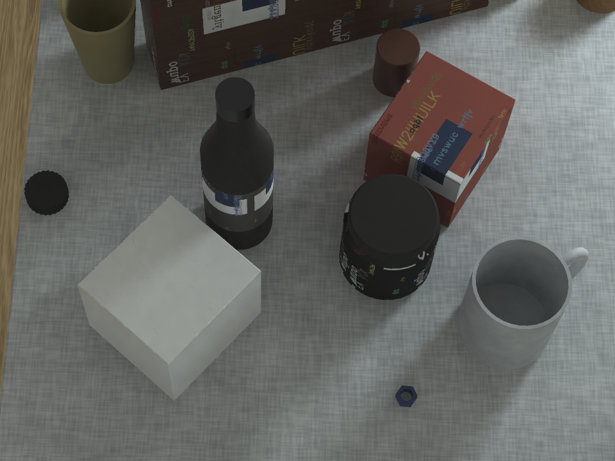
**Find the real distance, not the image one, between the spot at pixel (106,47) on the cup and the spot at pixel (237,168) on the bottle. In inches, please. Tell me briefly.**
About 8.2 inches.

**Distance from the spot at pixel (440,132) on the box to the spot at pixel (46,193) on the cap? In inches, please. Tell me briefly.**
~13.9 inches

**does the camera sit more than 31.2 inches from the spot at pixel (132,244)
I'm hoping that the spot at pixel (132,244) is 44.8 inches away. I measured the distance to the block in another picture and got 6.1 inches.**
Yes.

